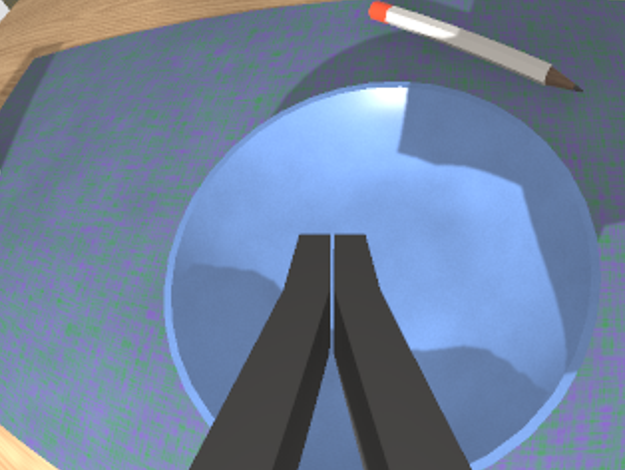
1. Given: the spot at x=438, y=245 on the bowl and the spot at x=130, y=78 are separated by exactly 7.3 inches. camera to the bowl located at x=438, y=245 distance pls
Approximately 4.7 inches.
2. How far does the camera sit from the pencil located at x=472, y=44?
Approximately 5.6 inches.
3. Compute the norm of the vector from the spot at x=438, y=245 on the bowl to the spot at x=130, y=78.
7.3 inches.
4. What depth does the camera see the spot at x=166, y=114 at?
Approximately 7.3 inches.
